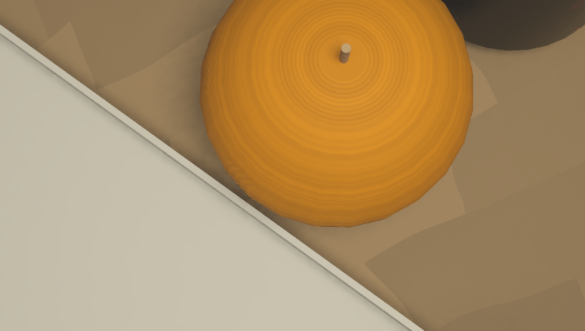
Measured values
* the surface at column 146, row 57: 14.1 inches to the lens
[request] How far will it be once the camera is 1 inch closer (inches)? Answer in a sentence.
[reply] That comes to 13.1 inches.
